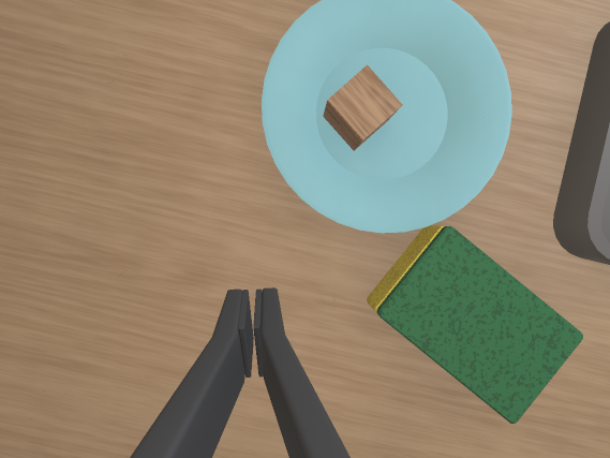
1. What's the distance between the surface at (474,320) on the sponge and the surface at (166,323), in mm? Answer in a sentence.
A straight line from the surface at (474,320) on the sponge to the surface at (166,323) would be 178 mm long.
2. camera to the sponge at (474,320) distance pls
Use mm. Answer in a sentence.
The camera is separated from the sponge at (474,320) by 185 mm.
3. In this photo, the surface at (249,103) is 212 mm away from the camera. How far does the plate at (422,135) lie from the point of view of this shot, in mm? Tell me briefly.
The plate at (422,135) sits 212 mm from the camera.
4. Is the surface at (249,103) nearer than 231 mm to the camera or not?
Yes.
